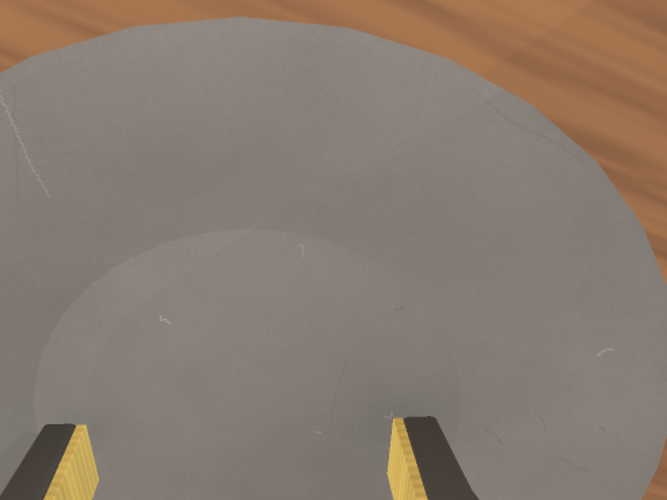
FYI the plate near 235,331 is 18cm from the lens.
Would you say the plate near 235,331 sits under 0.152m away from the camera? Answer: No
